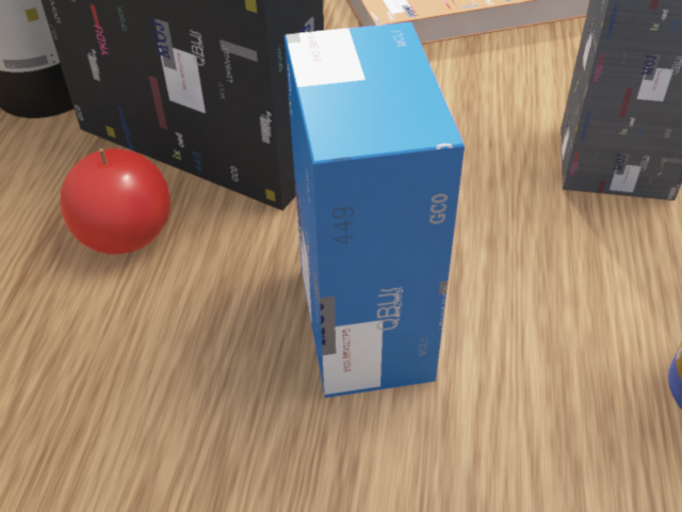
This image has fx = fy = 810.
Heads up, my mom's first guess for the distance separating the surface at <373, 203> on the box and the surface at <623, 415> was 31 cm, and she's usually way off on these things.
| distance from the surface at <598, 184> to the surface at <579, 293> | 9.1 cm |
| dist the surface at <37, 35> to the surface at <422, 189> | 34.9 cm |
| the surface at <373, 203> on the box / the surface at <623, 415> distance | 18.8 cm |
